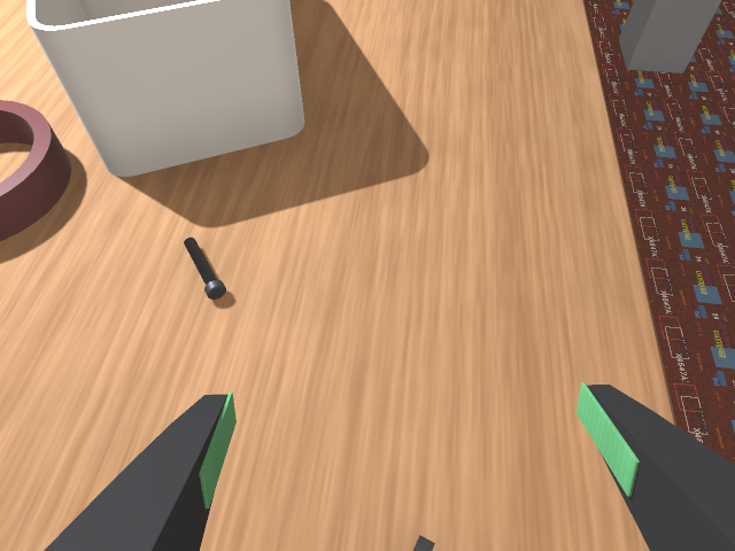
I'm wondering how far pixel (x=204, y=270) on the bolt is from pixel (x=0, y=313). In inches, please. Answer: 3.8 in.
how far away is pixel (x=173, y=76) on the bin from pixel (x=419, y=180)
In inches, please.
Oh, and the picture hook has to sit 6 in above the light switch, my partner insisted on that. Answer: 5.5 in.
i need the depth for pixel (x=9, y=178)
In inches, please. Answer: 10.6 in.
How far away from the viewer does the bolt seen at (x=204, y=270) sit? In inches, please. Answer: 10 in.
